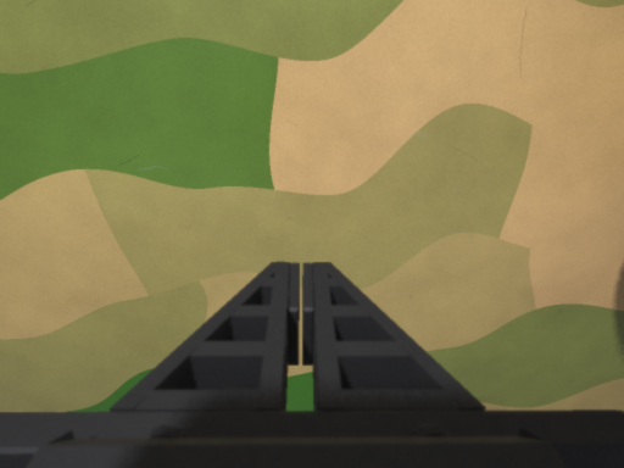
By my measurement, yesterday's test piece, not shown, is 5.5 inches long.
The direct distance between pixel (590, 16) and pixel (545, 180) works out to 2.4 inches.
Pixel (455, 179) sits 6.3 inches from the camera.
